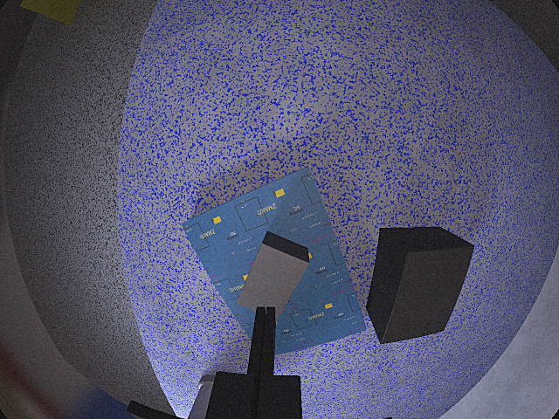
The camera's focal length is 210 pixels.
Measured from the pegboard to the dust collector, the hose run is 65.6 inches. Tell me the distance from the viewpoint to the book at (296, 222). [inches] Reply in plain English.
Along the camera's viewing axis, the book at (296, 222) is 8.2 inches out.
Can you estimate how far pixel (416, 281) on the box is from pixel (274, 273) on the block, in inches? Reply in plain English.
The Euclidean distance from pixel (274, 273) on the block to pixel (416, 281) on the box measures 5.2 inches.
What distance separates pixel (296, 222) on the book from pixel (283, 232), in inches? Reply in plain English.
The direct distance between pixel (296, 222) on the book and pixel (283, 232) works out to 0.7 inches.
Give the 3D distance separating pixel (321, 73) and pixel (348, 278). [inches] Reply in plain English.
The Euclidean distance from pixel (321, 73) to pixel (348, 278) measures 8.7 inches.
